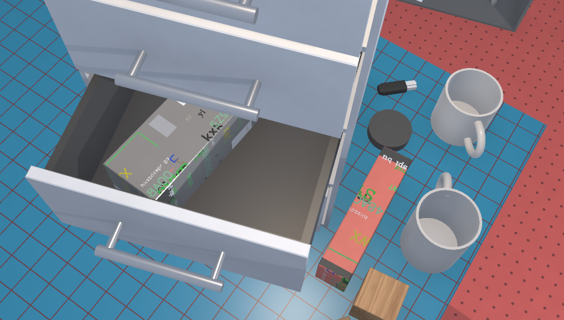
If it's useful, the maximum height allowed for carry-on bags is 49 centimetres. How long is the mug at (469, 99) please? 10.3 centimetres
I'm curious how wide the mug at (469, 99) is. 7.1 centimetres
